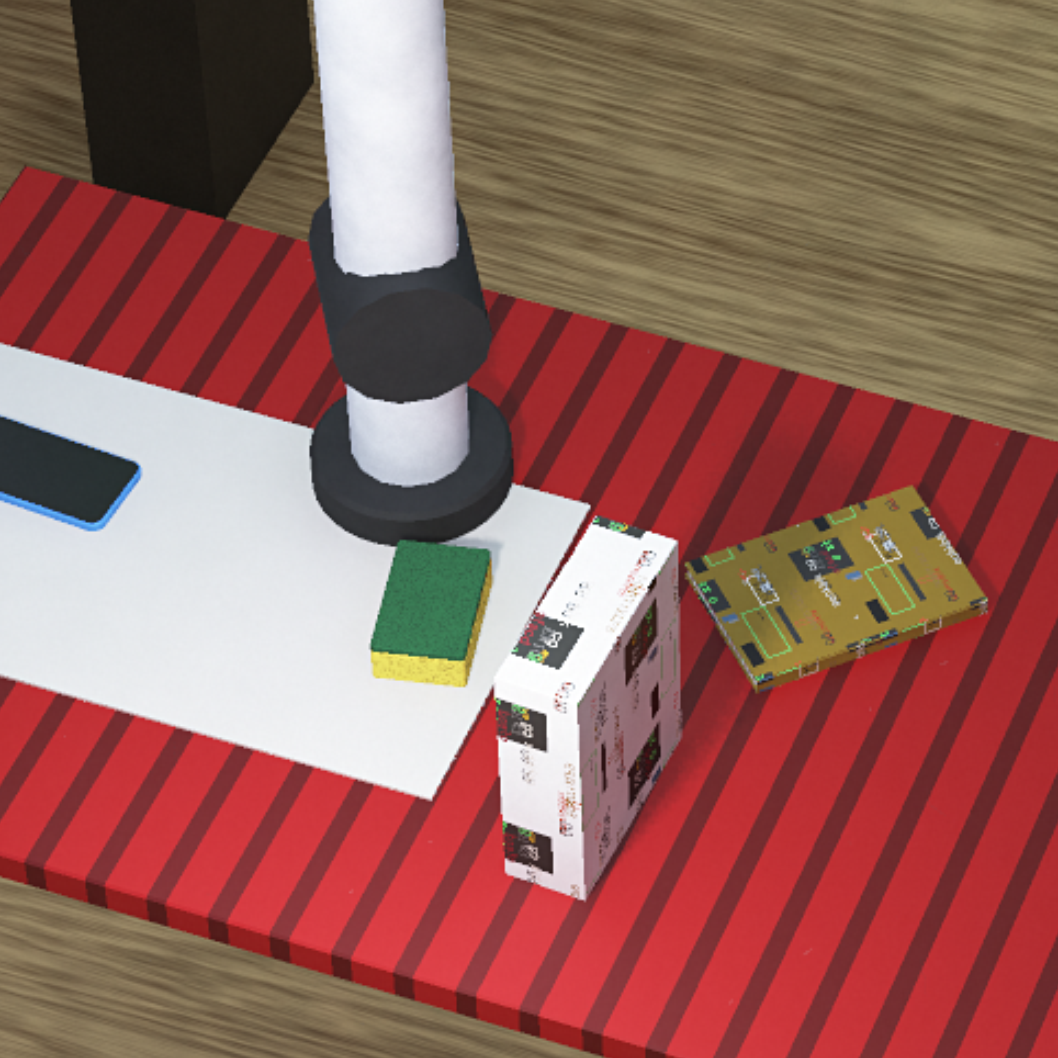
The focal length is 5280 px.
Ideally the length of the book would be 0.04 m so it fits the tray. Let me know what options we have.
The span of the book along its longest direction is 0.18 m.
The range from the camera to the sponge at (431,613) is 3.64 m.
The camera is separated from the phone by 3.76 m.
